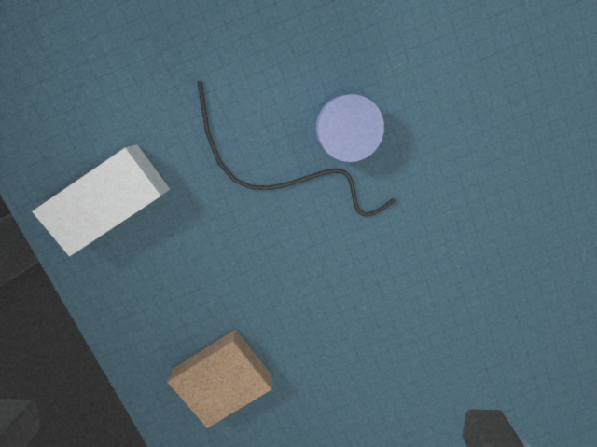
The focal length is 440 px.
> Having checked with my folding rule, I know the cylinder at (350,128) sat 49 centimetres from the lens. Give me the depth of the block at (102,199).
around 49.4 centimetres
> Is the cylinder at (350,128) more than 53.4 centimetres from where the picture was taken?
no
